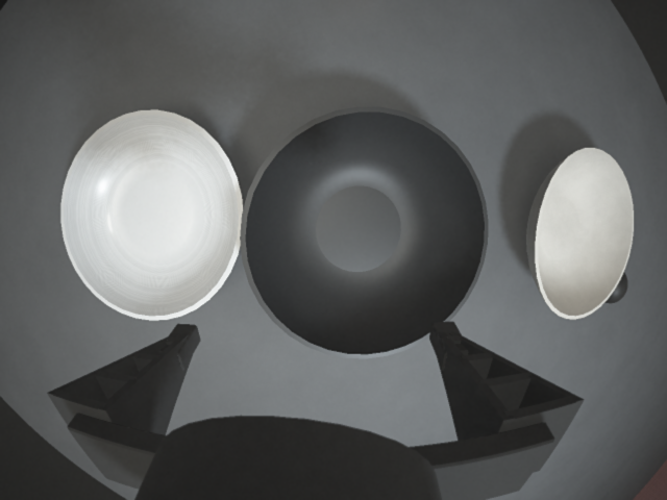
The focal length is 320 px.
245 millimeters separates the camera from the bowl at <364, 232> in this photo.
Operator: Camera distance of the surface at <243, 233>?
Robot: 186 millimeters
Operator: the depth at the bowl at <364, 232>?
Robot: 245 millimeters
